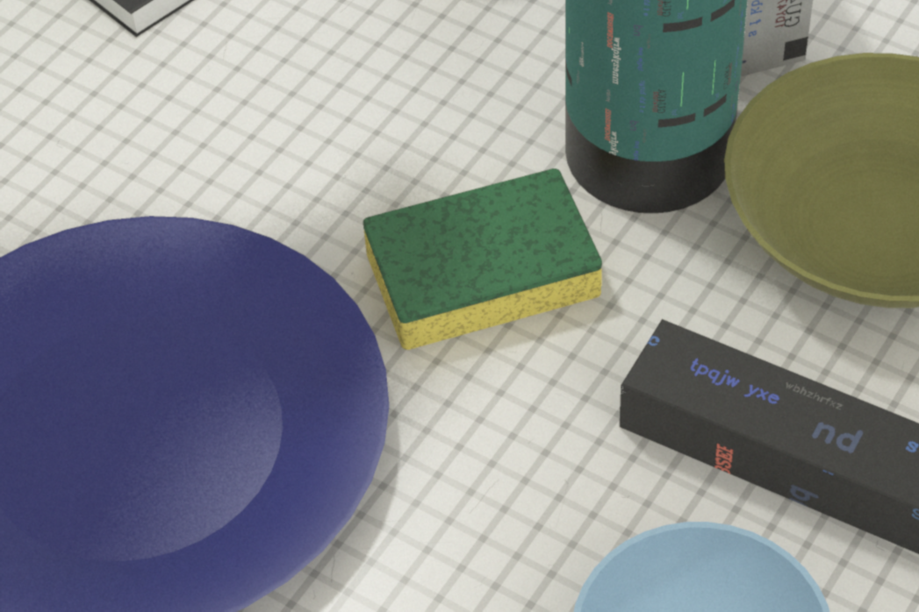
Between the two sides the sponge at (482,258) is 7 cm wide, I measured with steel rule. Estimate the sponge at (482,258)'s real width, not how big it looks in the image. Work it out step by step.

Actual size ≈ 7.0 cm (given)
So the width is 7.0 cm.
